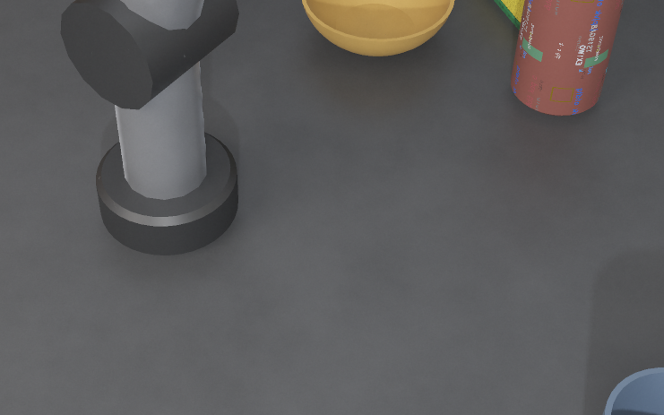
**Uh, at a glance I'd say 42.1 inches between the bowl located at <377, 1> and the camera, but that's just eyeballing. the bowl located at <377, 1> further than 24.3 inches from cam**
Yes.

